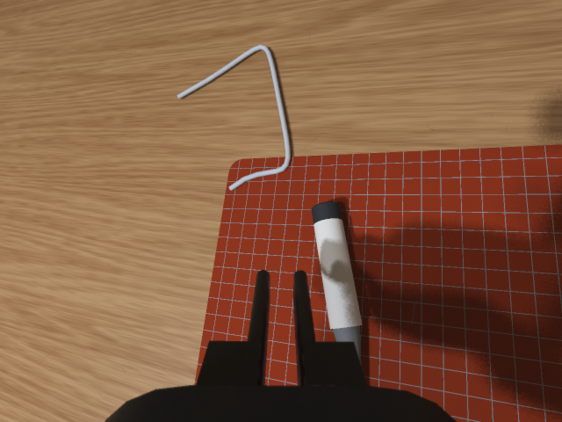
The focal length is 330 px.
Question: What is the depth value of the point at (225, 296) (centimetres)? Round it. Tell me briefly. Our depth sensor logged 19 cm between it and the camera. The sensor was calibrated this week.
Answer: 19 cm from the camera.

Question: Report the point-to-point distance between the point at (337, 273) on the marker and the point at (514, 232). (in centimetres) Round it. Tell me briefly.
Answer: Straight line: 8 cm.

